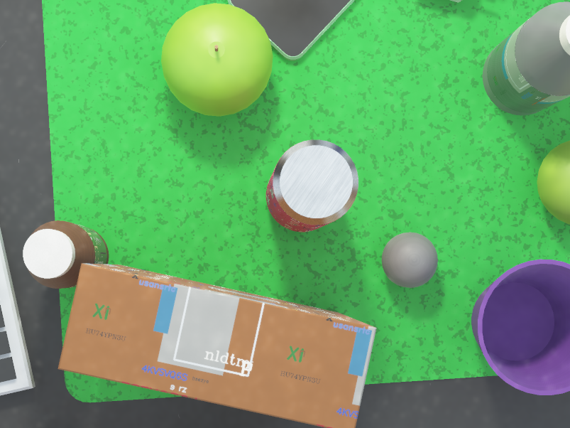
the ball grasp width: 0.039 m.
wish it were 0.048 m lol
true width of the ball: 0.039 m.
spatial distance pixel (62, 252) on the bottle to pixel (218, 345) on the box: 0.13 m.
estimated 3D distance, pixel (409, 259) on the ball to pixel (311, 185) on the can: 0.129 m.
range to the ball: 0.768 m.
